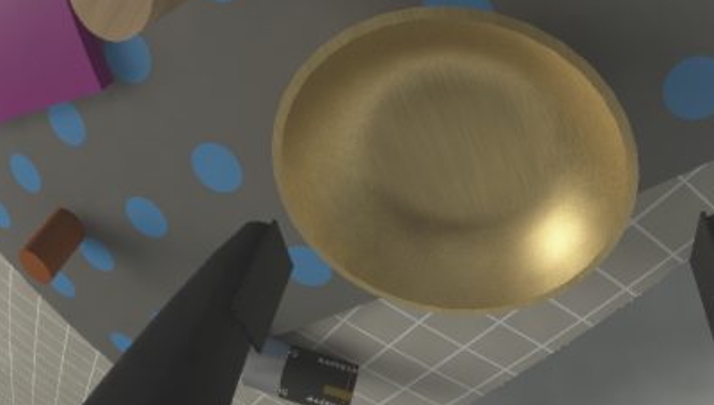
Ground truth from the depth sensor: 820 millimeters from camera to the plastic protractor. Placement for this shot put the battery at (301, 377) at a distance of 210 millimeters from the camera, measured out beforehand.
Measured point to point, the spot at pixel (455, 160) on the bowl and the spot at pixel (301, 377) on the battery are 110 millimeters apart.
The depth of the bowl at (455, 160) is 150 millimeters.
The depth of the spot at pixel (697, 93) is 122 millimeters.
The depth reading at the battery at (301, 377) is 210 millimeters.
